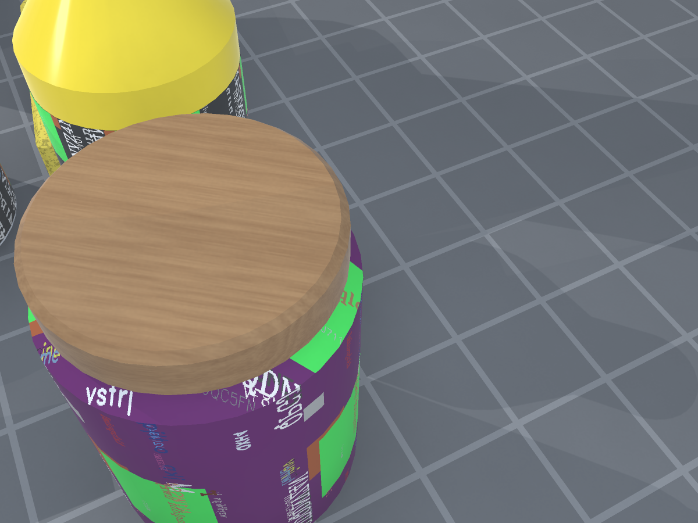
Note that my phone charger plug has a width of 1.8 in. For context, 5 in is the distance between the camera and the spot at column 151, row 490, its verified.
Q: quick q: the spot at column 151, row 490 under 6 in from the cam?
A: Yes
